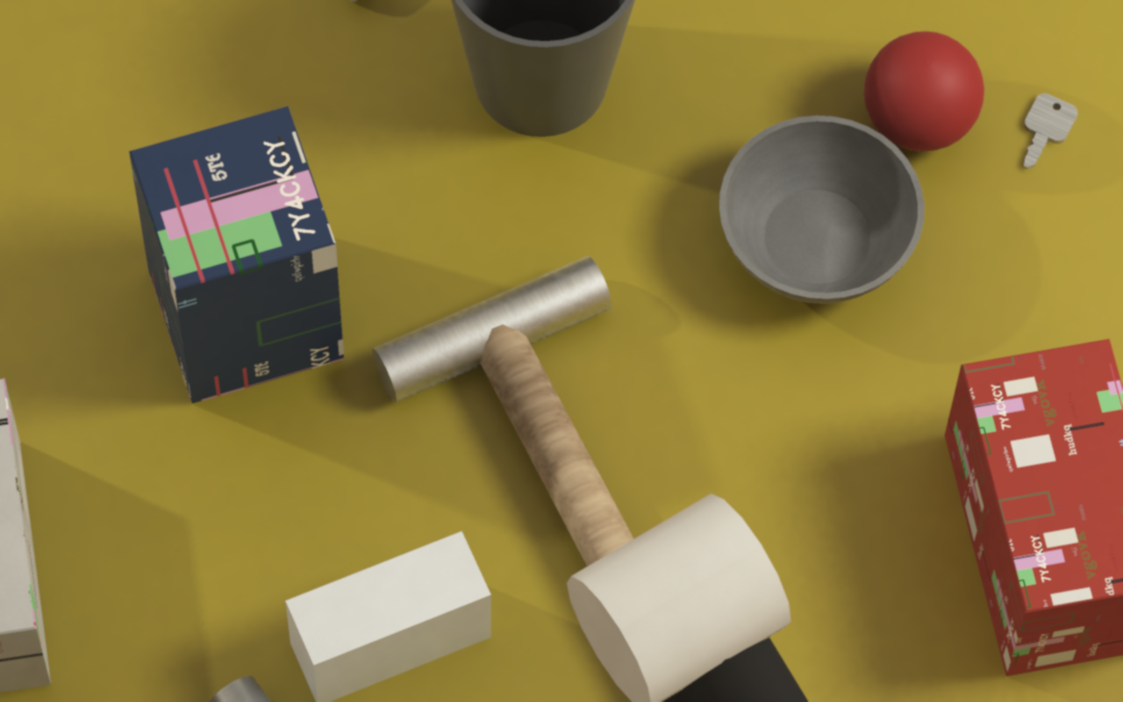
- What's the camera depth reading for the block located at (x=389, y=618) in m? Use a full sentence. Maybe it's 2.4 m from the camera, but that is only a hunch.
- The camera sees the block located at (x=389, y=618) at a depth of 1.9 m.
